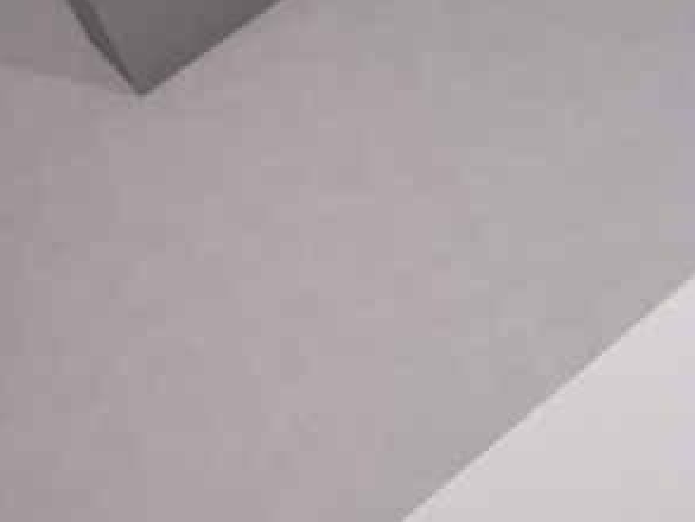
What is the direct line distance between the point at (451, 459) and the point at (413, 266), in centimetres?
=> 33 cm
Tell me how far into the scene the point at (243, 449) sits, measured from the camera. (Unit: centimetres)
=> 152 cm
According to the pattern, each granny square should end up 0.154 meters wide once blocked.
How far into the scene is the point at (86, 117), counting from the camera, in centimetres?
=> 192 cm
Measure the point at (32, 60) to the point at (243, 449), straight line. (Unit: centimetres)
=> 98 cm
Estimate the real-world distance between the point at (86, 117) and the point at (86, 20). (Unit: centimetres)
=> 18 cm
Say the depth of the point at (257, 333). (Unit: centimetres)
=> 162 cm
